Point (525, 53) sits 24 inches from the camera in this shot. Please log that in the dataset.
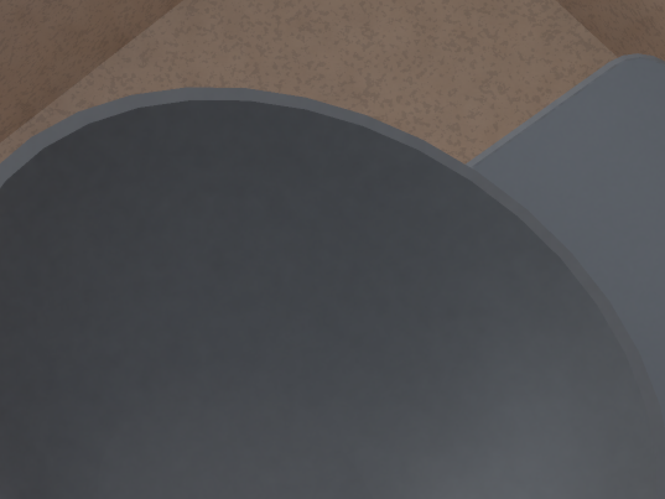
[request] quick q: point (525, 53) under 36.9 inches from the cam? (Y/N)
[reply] Y
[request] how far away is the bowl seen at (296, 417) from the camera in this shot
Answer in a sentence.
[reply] The camera is 19.6 inches from the bowl seen at (296, 417).
